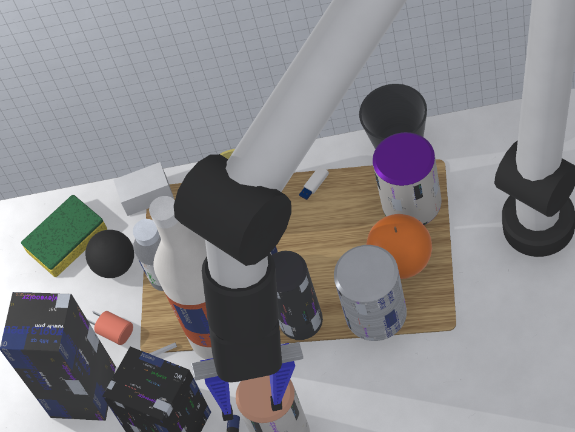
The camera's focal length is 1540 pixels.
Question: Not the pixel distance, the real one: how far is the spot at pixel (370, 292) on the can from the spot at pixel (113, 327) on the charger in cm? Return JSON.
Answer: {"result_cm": 34}

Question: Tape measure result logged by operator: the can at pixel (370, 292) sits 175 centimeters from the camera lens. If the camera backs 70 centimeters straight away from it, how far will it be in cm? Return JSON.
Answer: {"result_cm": 245}

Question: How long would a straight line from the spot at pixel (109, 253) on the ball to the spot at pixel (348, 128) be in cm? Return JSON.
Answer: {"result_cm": 77}

